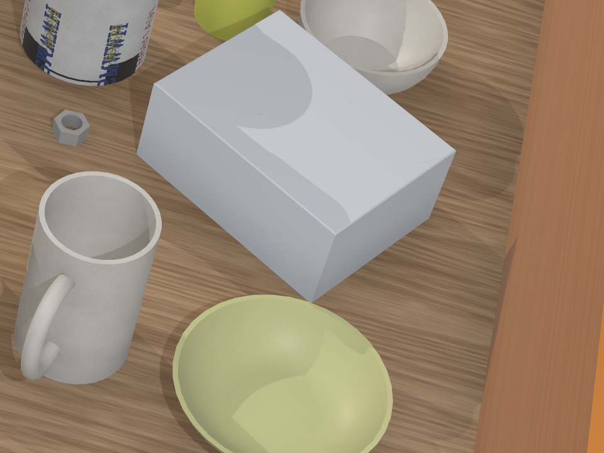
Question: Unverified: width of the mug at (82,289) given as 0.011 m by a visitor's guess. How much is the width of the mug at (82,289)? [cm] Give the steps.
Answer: Depth ≈ 114.5 cm
Edges: (26, 267), (144, 291)
Span in pixels = sqrt((144 - 26)^2 + (291 - 267)^2) = 120 px
Focal length ≈ 2140 px
Real span = depth * span in pixels / focal length = 114.5 * 120 / 2140 = 6.4 cm
